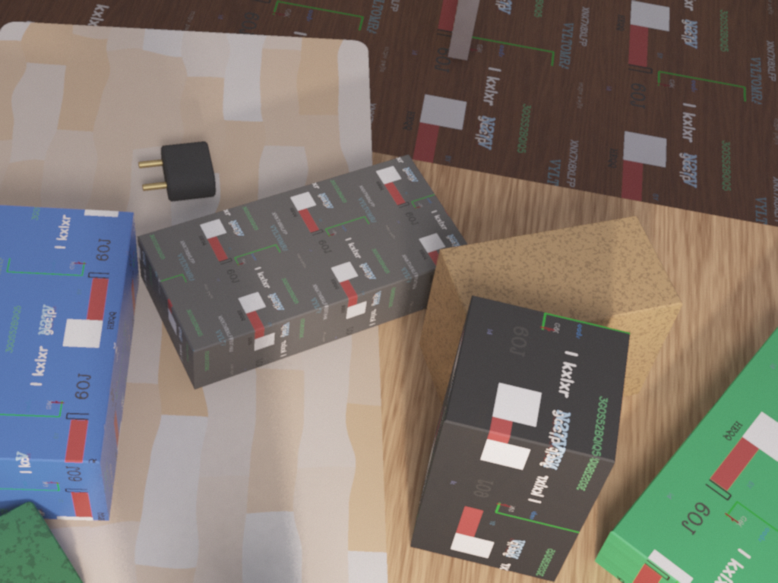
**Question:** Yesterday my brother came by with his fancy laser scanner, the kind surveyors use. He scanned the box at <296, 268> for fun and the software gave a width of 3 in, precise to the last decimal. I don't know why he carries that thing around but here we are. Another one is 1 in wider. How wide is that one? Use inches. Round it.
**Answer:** 4 in

